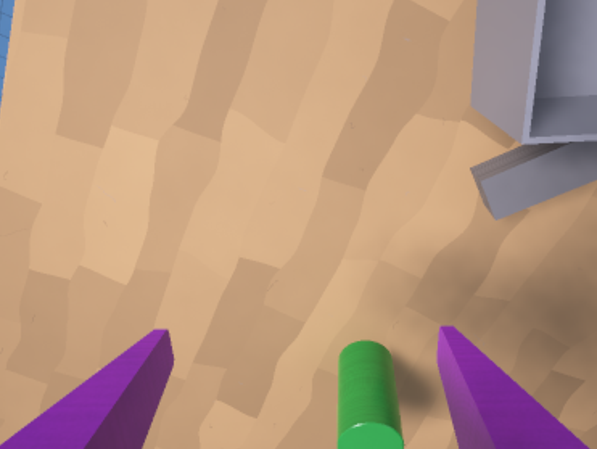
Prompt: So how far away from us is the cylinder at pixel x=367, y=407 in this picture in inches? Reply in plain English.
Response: Relative to the camera, the cylinder at pixel x=367, y=407 sits at a depth of 10.8 inches.

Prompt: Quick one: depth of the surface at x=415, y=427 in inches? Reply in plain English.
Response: The camera sees the surface at x=415, y=427 at a depth of 14.3 inches.

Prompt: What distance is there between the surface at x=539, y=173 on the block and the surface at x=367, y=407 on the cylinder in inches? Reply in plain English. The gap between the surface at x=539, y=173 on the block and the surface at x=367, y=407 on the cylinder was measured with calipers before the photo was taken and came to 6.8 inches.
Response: The direct distance between the surface at x=539, y=173 on the block and the surface at x=367, y=407 on the cylinder works out to 6.8 inches.

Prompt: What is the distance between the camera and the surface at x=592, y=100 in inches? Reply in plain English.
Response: Along the camera's viewing axis, the surface at x=592, y=100 is 8.8 inches out.

